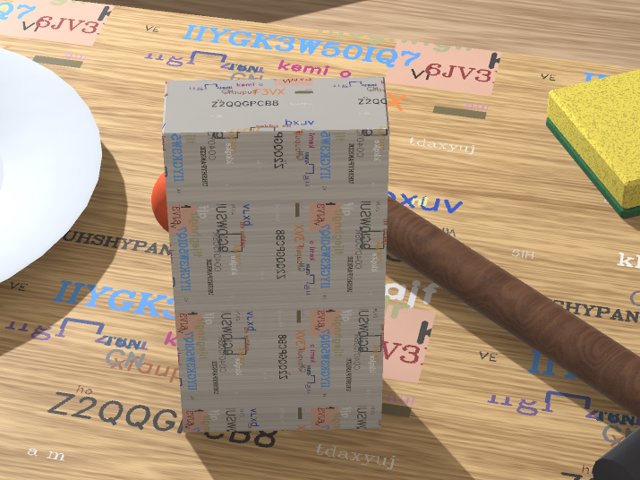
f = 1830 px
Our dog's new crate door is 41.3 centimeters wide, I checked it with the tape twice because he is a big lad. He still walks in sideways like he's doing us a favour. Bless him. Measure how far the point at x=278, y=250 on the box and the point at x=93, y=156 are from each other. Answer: 23.9 centimeters
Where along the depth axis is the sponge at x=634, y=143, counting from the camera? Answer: 97.9 centimeters
